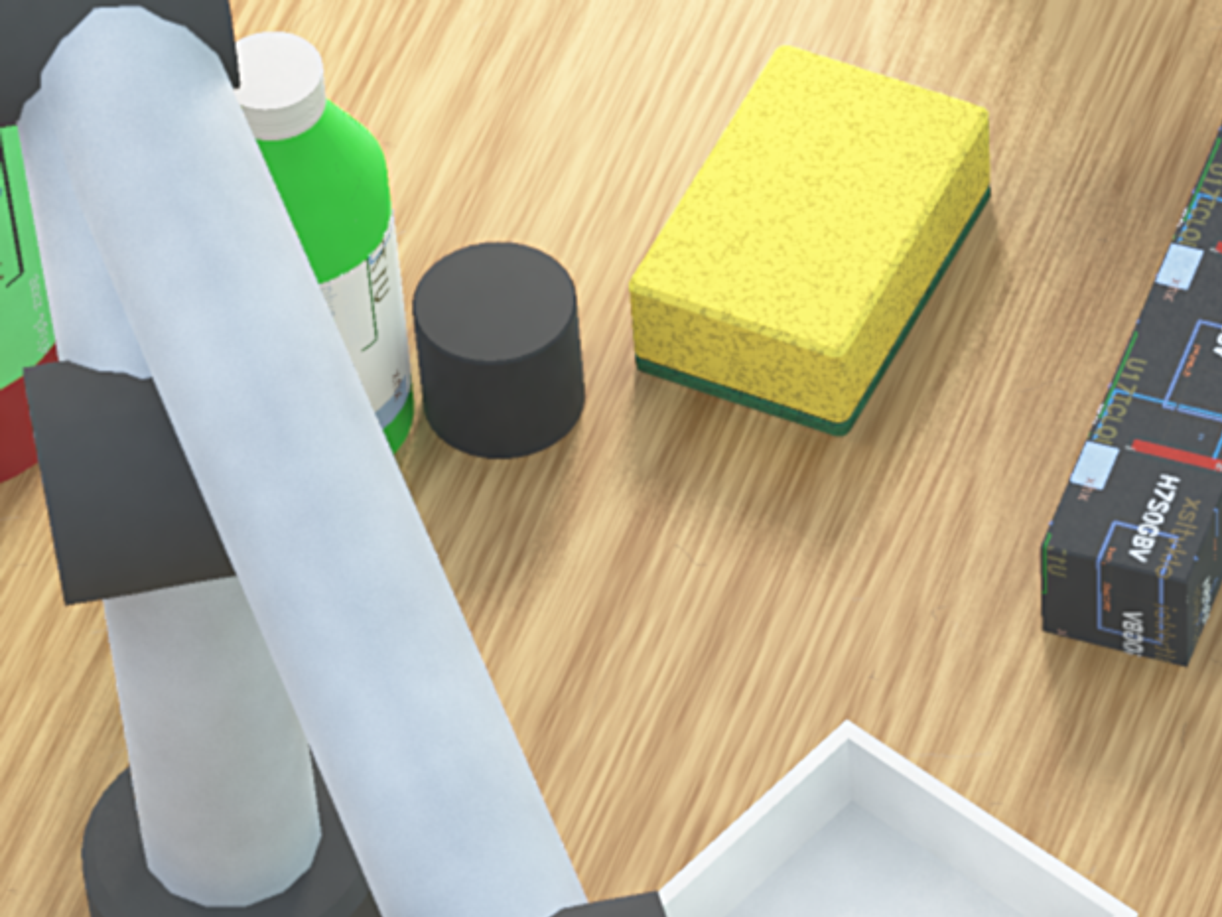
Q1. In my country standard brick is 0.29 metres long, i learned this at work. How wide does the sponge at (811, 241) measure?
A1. roughly 0.08 metres

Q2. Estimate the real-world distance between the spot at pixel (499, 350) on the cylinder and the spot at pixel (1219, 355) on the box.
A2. roughly 0.21 metres

